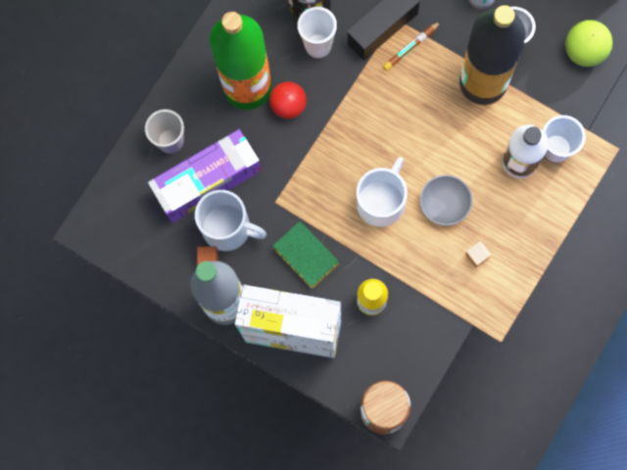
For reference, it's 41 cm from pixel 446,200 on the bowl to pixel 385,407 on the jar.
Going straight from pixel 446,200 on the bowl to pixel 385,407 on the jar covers 41 cm.
